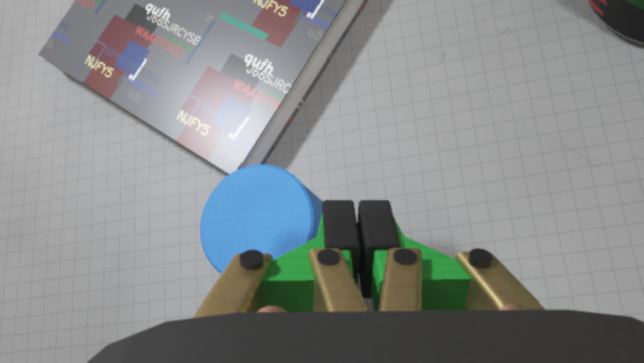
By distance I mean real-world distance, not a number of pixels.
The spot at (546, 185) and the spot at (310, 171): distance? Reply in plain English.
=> The vector from the spot at (546, 185) to the spot at (310, 171) has a length of 9.8 cm.
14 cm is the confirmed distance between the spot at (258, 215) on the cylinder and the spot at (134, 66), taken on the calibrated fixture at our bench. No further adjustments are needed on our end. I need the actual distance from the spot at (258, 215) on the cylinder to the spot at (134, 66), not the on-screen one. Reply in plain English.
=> A string stretched from the spot at (258, 215) on the cylinder to the spot at (134, 66) would measure 14 cm.
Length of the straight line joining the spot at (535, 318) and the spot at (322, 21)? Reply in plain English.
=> The vector from the spot at (535, 318) to the spot at (322, 21) has a length of 21.9 cm.
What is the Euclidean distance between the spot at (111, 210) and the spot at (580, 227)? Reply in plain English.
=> From the spot at (111, 210) to the spot at (580, 227) it is 22.9 cm.
